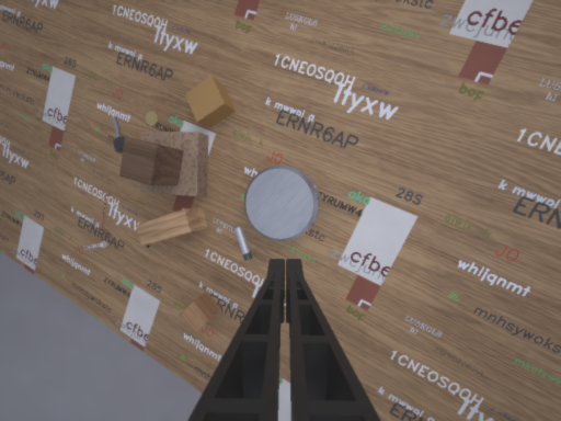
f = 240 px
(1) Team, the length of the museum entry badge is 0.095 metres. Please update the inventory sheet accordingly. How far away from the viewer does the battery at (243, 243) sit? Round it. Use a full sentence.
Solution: The range from the camera to the battery at (243, 243) is 0.31 metres.
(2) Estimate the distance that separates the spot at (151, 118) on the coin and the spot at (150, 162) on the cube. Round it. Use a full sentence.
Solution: The Euclidean distance from the spot at (151, 118) on the coin to the spot at (150, 162) on the cube measures 0.11 metres.
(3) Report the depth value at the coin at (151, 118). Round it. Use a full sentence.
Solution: The camera sees the coin at (151, 118) at a depth of 0.34 metres.
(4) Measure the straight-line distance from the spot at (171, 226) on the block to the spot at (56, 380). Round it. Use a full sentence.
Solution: The distance from the spot at (171, 226) on the block to the spot at (56, 380) is 0.58 metres.
